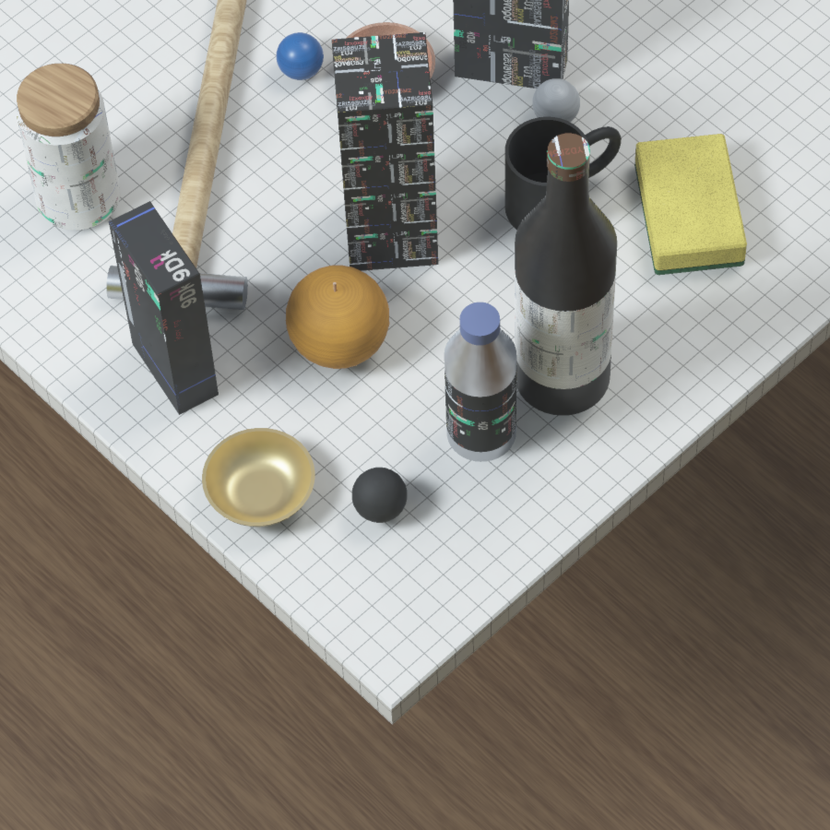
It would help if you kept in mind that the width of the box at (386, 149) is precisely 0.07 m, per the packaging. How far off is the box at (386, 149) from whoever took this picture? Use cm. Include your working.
Actual span = 7.0 cm (given)
Endpoints: (340, 155), (433, 148)
Span in the image = sqrt((433 - 340)**2 + (155 - 148)**2) = 93 px
Focal length ~ 3070 px
Depth = focal length * actual span / span in the image = 3070 * 7.0 / 93 = 231.1 cm
